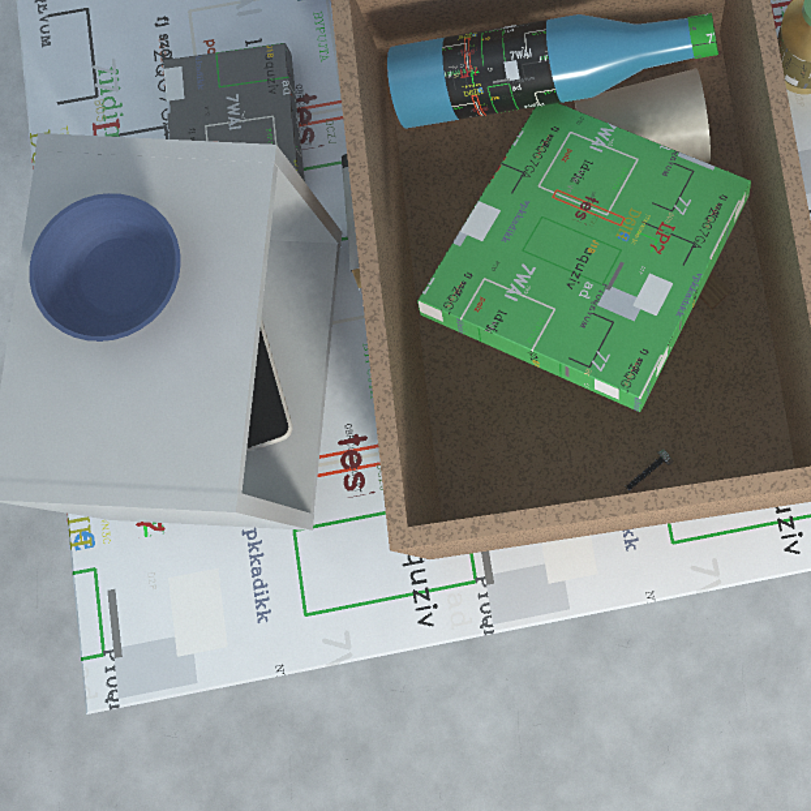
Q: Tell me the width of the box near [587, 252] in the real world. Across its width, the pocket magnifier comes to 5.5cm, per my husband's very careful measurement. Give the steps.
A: Depth ≈ 109.7 cm
Edges: (481, 195), (695, 302)
Apparent size = √((695 − 481)² + (302 − 195)²) = 239 px
Focal length ≈ 1590 px
True size = depth × apparent size ÷ focal length = 109.7 × 239 ÷ 1590 = 16.5 cm
